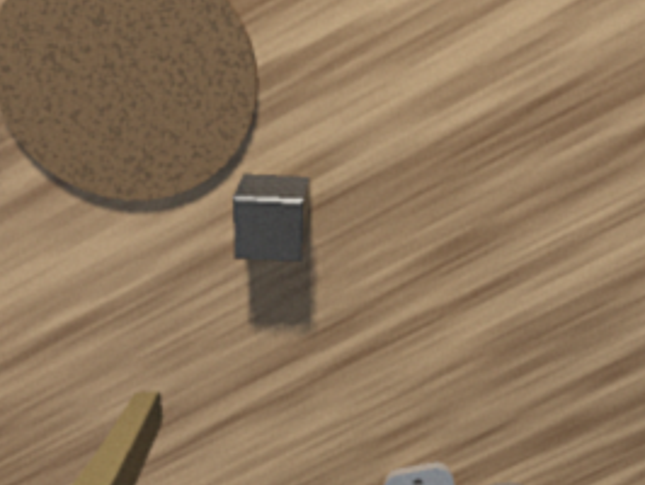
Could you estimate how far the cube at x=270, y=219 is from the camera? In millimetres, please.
309 mm.

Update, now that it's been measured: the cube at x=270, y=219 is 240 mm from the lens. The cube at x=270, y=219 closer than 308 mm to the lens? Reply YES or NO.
YES.

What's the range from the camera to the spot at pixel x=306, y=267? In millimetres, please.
265 mm.

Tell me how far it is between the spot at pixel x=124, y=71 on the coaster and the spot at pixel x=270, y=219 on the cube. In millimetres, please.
53 mm.

